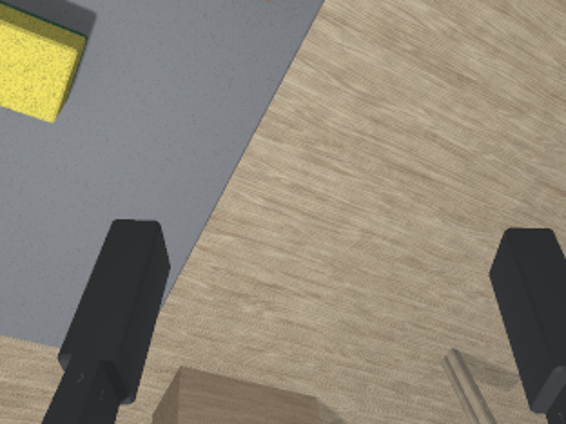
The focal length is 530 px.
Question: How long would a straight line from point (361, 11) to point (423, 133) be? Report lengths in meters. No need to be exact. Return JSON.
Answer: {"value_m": 0.42}

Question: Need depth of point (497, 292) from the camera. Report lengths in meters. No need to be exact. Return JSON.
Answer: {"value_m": 0.1}

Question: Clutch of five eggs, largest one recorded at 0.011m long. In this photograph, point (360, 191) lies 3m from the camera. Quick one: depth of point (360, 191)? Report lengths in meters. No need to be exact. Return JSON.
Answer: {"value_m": 3}

